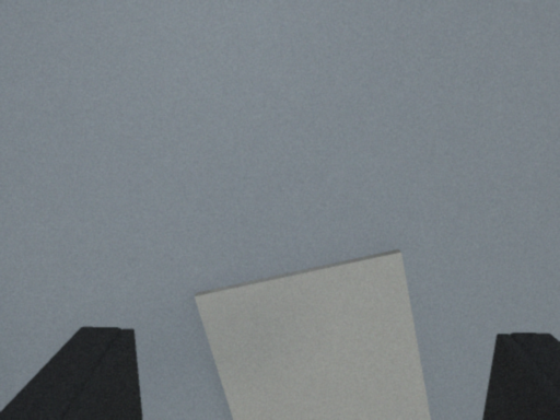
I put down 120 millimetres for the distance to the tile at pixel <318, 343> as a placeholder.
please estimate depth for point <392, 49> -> 113 millimetres.
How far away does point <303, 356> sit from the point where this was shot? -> 134 millimetres.
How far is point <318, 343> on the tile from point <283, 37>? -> 88 millimetres.
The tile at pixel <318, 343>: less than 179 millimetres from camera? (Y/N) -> Y.
